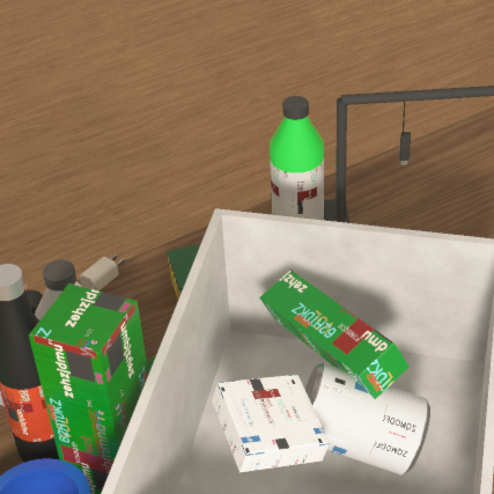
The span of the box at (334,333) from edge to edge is 1.9 inches.
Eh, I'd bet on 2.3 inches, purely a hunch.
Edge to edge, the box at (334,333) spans 1.9 inches.
